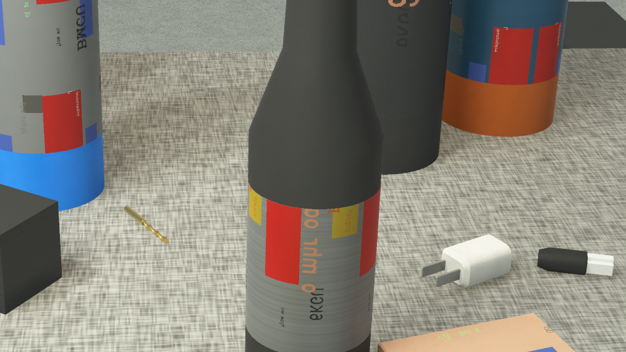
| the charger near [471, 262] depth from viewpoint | 71 cm |
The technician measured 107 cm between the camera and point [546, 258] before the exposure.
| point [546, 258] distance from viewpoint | 107 cm |
